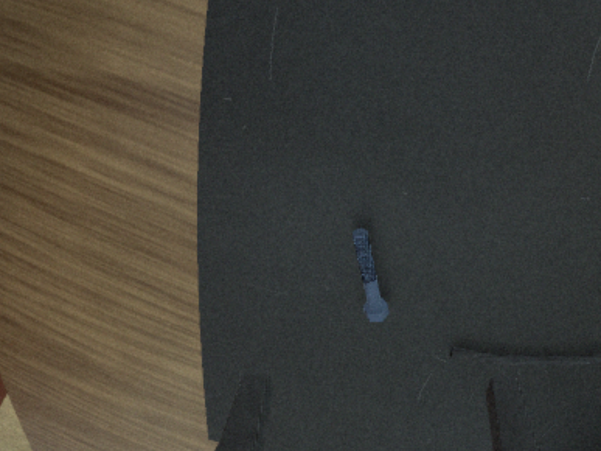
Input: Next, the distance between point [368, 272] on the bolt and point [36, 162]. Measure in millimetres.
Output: 154 millimeters.
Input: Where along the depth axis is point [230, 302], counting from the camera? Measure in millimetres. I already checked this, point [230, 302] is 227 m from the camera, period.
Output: About 227 millimeters, going by the photo. Is 227 m a typo?
